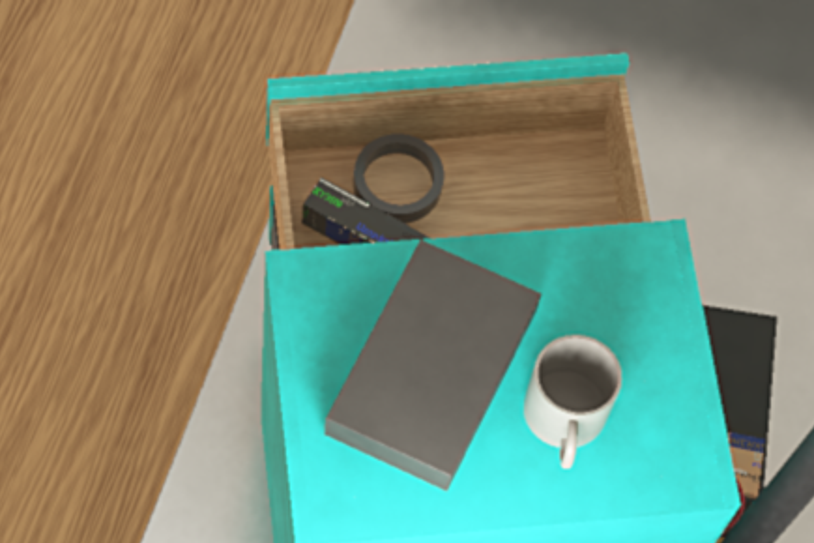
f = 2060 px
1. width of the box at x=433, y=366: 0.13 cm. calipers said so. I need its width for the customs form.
0.13 cm can't be right. It looks like about 0.13 meters.
